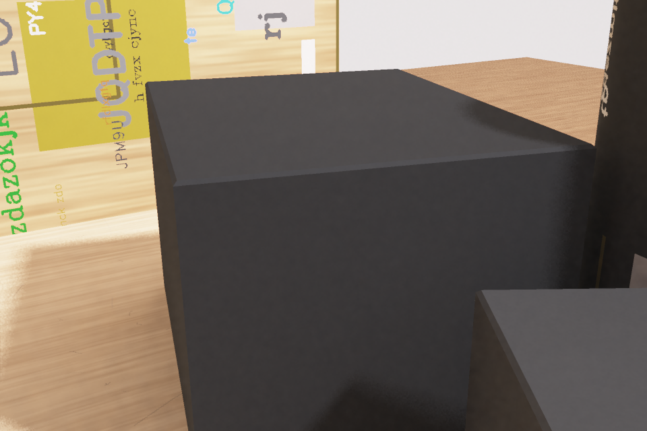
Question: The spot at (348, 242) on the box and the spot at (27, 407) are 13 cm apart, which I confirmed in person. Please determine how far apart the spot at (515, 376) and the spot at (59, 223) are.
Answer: 40.1 cm

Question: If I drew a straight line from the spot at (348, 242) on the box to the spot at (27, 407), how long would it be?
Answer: 13 cm

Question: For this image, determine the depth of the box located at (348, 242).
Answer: 17.1 cm

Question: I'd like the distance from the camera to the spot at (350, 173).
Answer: 16.5 cm

